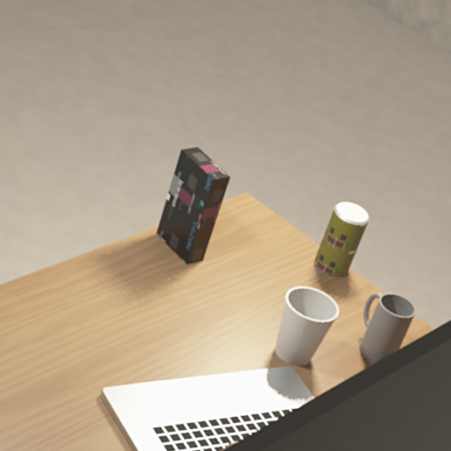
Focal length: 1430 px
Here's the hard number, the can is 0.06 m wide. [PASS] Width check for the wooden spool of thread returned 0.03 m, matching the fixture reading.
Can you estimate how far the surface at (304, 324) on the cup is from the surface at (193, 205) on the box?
0.3 m.
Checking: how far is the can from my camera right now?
2.44 m.
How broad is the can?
0.06 m.
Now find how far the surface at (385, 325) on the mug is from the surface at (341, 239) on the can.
0.23 m.
